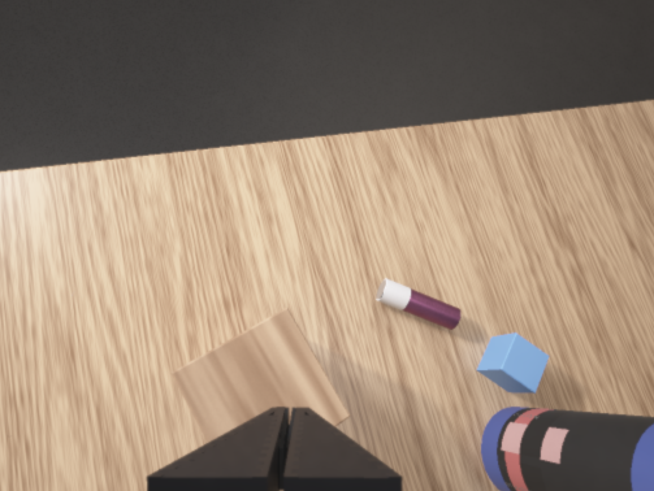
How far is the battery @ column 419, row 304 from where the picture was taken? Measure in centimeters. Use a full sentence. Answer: Relative to the camera, the battery @ column 419, row 304 sits at a depth of 24.2 cm.
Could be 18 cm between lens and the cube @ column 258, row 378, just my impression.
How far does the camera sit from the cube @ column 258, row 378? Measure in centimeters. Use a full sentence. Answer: Seen from the camera, the cube @ column 258, row 378 lies at a depth of 17 cm.
